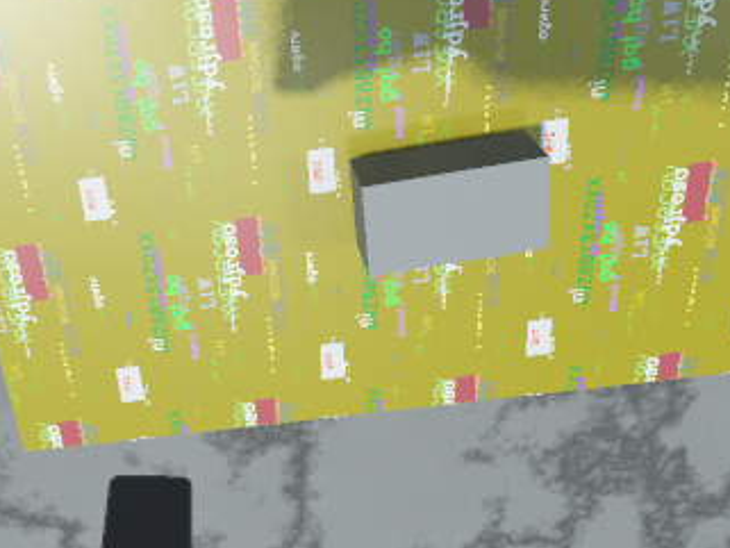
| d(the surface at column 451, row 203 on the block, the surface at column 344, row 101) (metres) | 0.032 |
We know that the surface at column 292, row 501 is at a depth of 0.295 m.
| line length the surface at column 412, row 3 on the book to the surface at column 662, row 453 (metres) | 0.174 |
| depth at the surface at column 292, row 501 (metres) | 0.295 |
